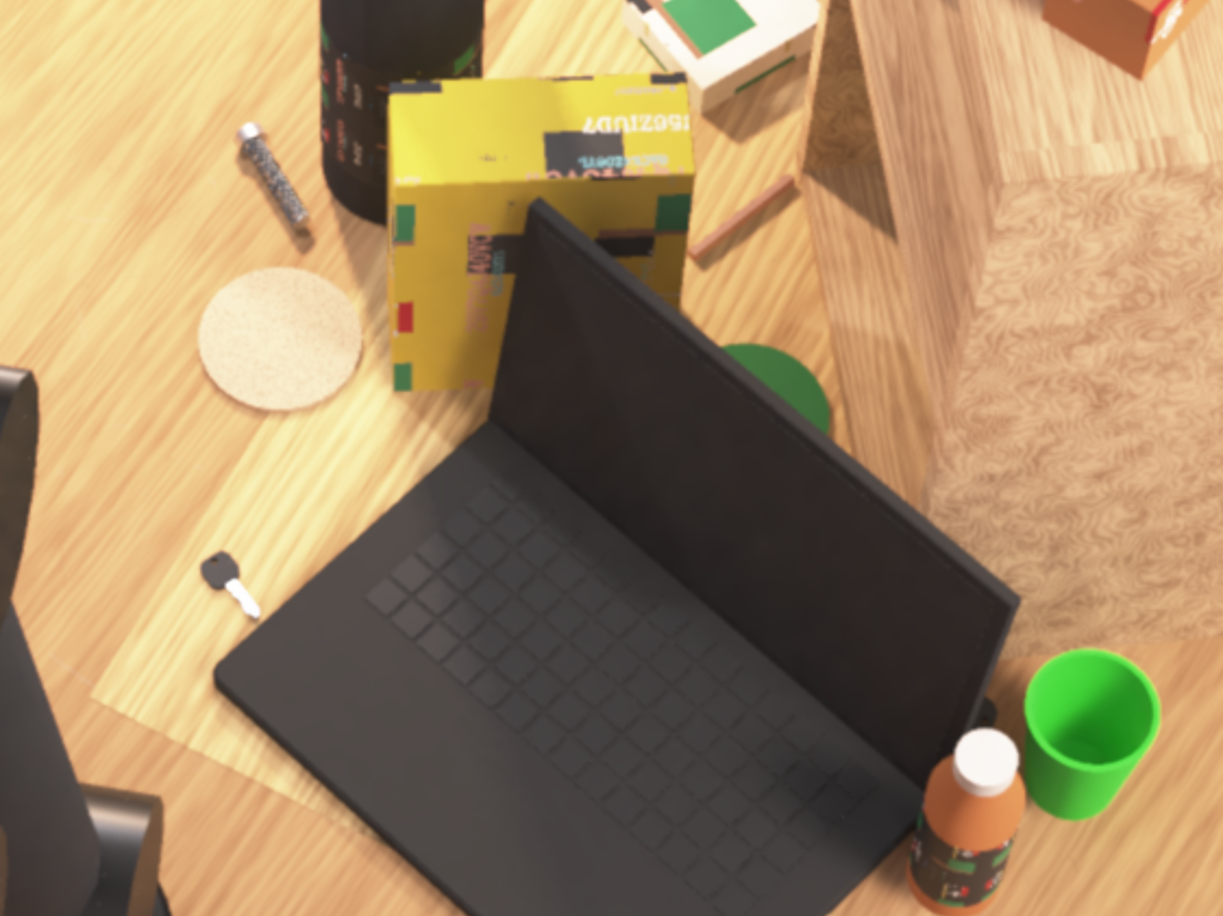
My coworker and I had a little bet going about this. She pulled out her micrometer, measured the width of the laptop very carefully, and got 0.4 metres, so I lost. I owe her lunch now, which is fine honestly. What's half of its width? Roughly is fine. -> 0.2 metres
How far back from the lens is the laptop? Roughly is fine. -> about 3.1 metres
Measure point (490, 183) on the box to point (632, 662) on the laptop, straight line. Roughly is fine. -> about 0.3 metres
